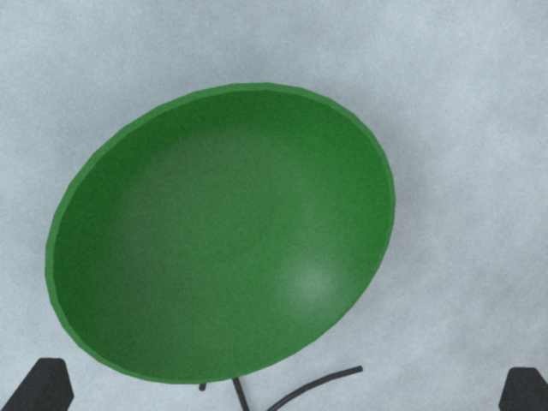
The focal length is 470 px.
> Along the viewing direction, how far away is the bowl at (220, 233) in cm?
26.1
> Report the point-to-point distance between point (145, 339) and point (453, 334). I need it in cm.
28
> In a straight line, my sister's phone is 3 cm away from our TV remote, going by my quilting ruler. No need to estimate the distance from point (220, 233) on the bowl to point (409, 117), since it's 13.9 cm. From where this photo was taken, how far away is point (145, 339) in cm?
26.7
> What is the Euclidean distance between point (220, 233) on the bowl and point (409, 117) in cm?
13.9
